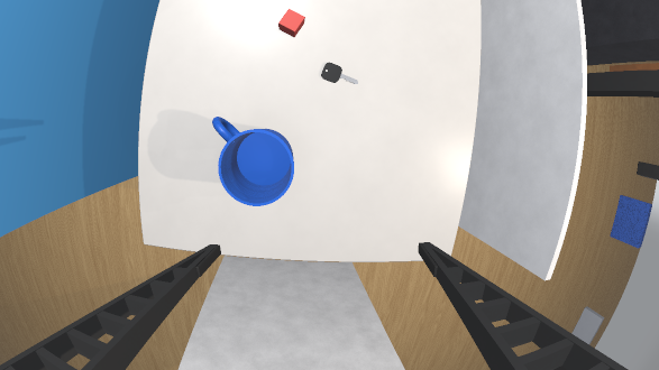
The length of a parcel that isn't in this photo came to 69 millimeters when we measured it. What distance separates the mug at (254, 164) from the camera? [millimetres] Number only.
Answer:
364
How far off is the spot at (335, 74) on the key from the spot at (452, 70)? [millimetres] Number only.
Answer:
192
